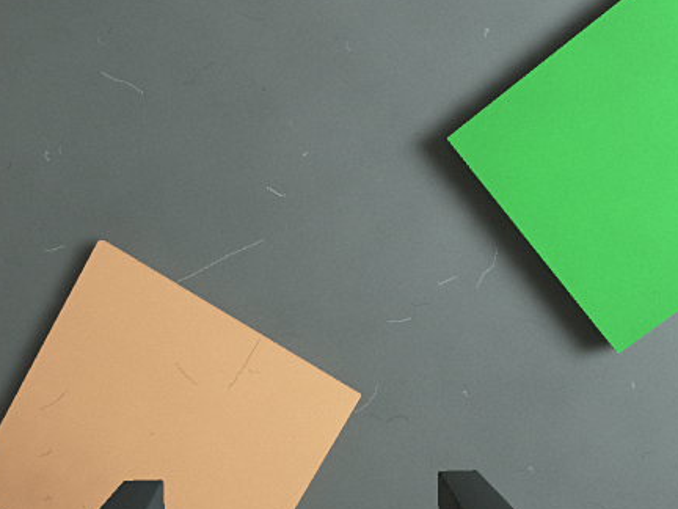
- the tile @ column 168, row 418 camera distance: 24.6 cm
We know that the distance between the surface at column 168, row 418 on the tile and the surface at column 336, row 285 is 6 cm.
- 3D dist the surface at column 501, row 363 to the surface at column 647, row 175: 6.1 cm
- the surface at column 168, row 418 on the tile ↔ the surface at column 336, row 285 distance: 6 cm
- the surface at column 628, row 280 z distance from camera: 22.8 cm
